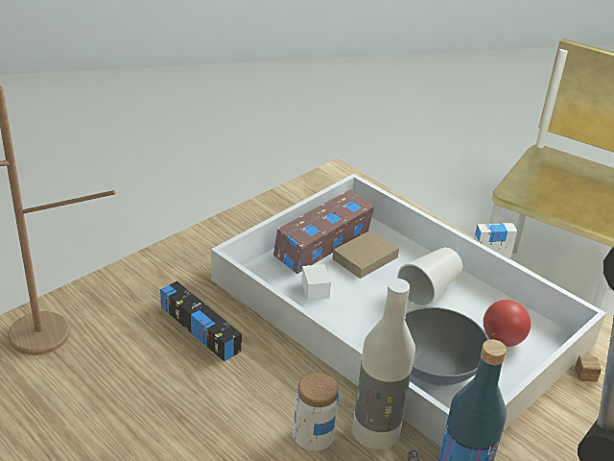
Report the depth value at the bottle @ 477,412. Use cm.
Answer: 114.9 cm.
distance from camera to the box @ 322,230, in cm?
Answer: 168.6 cm.
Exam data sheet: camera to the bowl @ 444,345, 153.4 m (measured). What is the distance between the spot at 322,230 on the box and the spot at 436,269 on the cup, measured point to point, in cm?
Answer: 23.8 cm.
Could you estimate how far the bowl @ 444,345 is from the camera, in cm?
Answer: That 153.4 m doesn't fit this picture. I'd estimate 153.4 cm.
